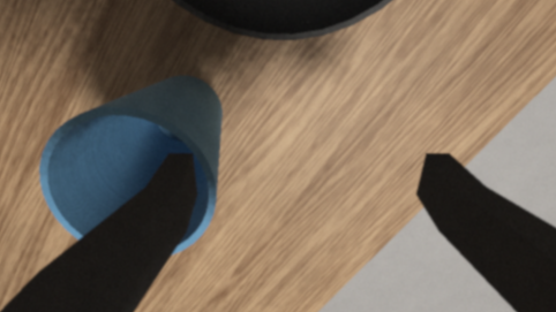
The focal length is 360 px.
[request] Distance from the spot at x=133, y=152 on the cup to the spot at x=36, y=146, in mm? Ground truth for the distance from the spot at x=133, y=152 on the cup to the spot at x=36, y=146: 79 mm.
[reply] 79 mm
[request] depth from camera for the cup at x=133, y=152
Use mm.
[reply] Approx. 168 mm
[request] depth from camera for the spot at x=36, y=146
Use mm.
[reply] Approx. 205 mm
